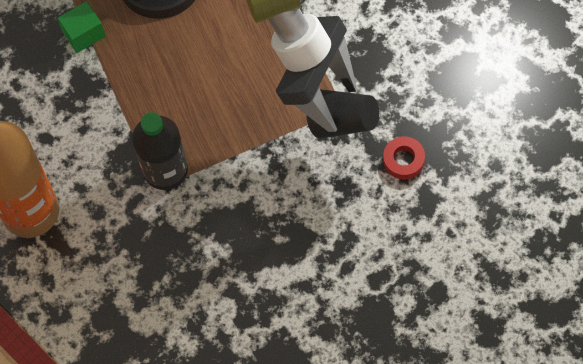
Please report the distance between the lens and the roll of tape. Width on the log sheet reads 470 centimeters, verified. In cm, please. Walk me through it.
470 centimeters can't be right, so I'll go by the picture.
Actual size ≈ 6.1 cm
Edges: (383, 158), (424, 158)
Size in the image = 424 − 383 = 41 px
Focal length ≈ 1620 px
Distance from the camera = focal length × actual size ÷ size in the image = 1620 × 6.1 ÷ 41 = 241.0 cm
